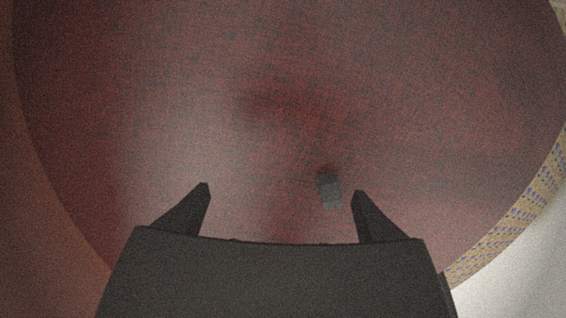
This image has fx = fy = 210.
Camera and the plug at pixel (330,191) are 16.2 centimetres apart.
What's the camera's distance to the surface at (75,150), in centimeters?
17.2cm.
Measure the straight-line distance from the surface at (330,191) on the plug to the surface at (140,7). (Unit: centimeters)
20.4cm.
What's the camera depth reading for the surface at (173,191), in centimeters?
19.5cm.
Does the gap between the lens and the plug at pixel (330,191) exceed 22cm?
No.
